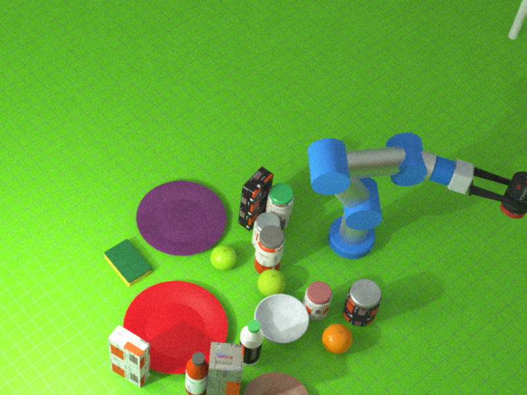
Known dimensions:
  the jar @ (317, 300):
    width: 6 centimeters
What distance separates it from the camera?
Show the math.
Real size = 6.0 cm (given)
Endpoints: (304, 297), (329, 304)
Apparent size = √((329 − 304)² + (304 − 297)²) = 26 px
Focal length ≈ 1040 px
Distance = focal length × real size ÷ apparent size = 1040 × 6.0 ÷ 26 = 240.0 cm
